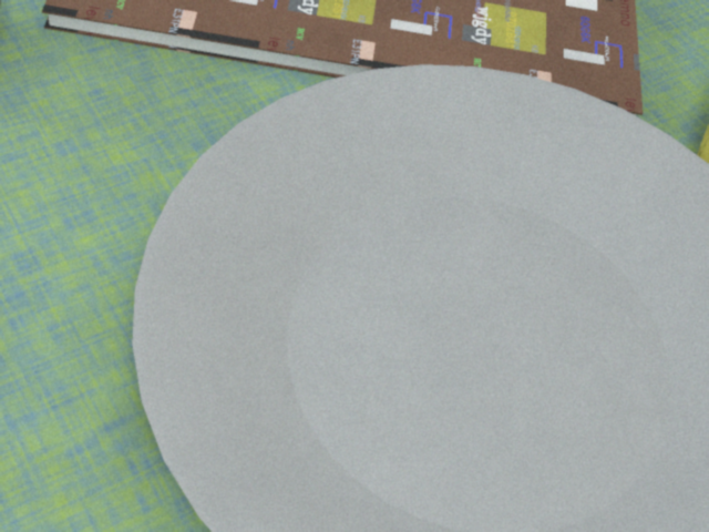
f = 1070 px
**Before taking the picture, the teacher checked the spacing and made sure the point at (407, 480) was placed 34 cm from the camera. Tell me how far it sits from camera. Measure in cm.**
34 cm.

